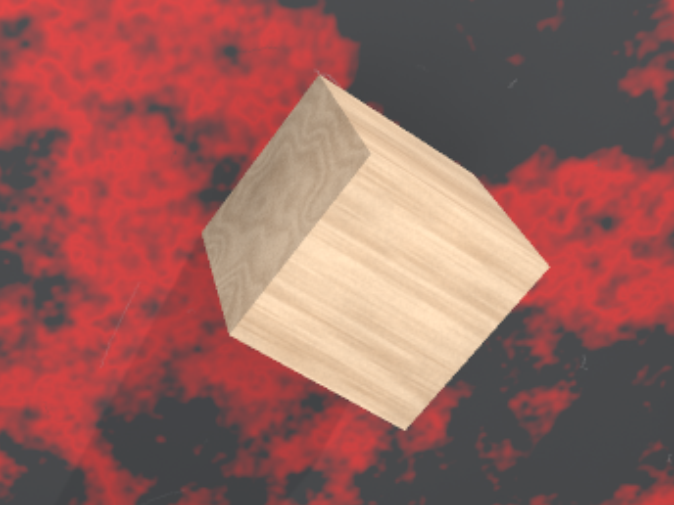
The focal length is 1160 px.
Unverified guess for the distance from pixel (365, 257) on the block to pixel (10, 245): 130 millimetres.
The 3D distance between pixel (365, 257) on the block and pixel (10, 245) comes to 93 millimetres.
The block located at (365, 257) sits 247 millimetres from the camera.
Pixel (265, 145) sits 284 millimetres from the camera.
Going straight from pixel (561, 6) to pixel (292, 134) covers 70 millimetres.
